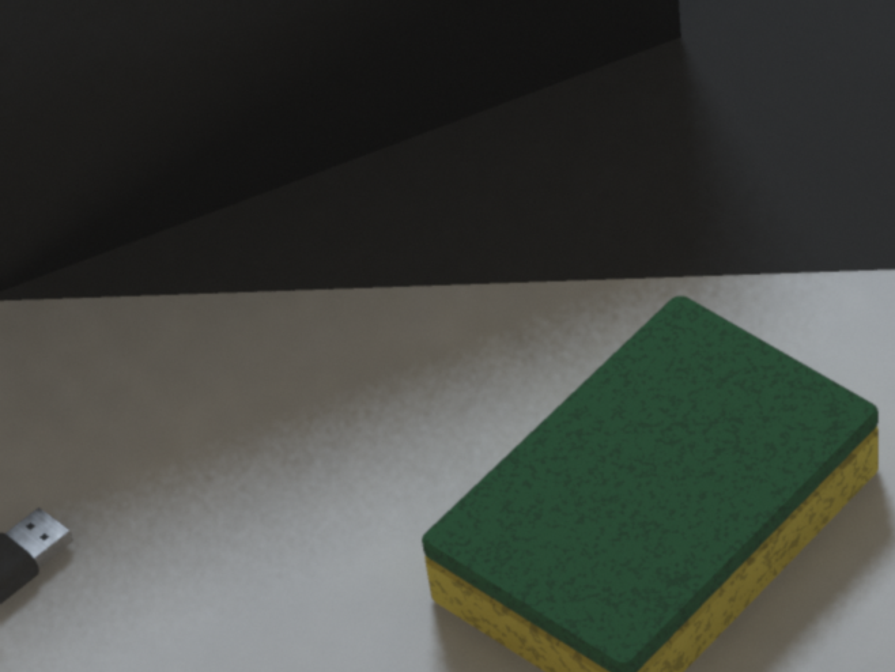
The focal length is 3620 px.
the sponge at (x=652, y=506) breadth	0.07 meters.
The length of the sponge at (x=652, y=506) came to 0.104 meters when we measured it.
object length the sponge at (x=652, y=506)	0.104 meters.
